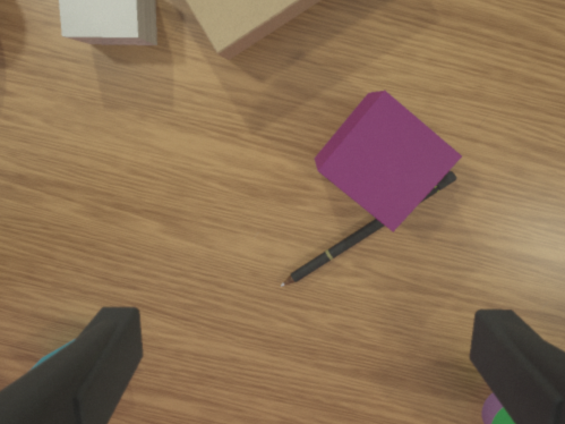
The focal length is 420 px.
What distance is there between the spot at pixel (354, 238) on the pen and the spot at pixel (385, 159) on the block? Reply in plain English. Just about 73 millimeters.
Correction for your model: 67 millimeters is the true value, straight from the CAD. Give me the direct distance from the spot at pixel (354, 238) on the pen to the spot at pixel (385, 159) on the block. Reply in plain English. Straight line: 67 millimeters.
